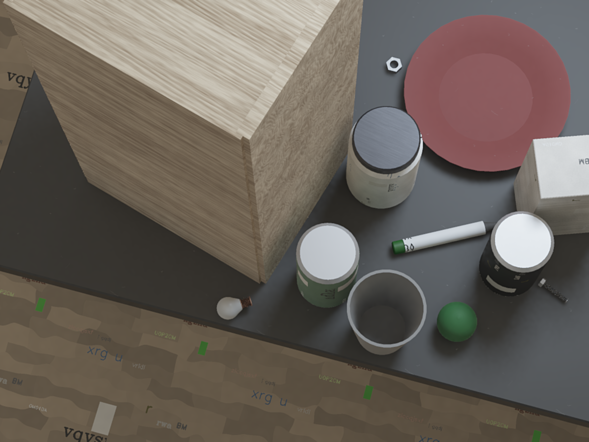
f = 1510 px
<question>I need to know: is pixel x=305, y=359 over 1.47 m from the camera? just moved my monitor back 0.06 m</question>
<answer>yes</answer>
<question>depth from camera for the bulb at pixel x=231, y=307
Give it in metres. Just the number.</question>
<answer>1.66</answer>
